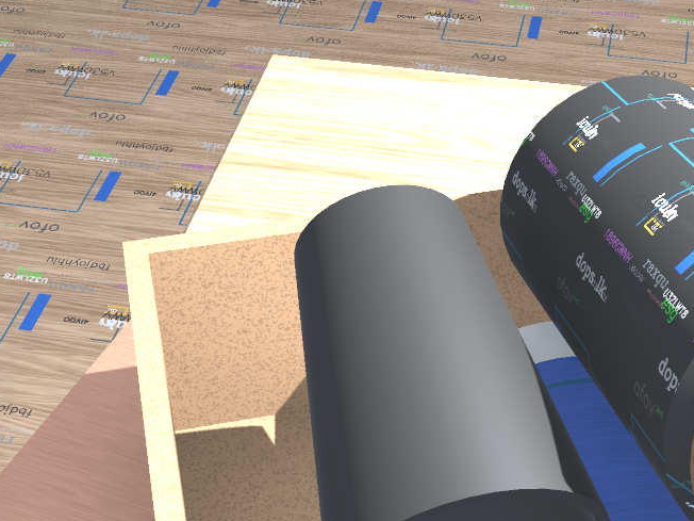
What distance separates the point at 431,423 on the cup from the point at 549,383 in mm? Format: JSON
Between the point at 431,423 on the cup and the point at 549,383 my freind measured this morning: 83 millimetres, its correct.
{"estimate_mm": 83}
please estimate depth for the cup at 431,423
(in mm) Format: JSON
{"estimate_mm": 315}
